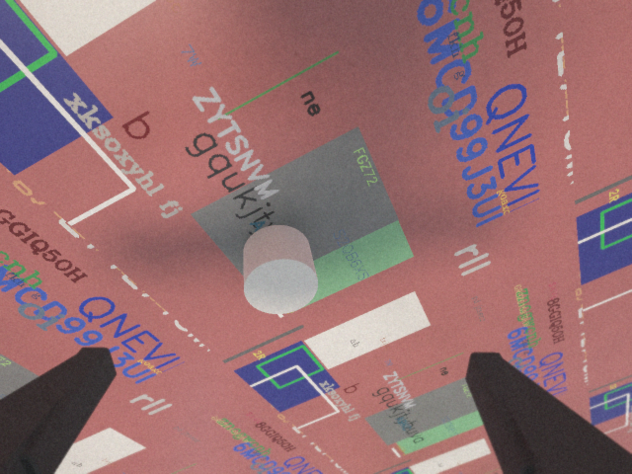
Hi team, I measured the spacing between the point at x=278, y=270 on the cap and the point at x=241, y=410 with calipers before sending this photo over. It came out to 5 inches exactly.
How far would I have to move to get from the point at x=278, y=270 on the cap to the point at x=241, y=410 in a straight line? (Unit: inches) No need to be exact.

5 inches

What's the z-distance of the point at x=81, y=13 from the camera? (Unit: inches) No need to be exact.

4 inches

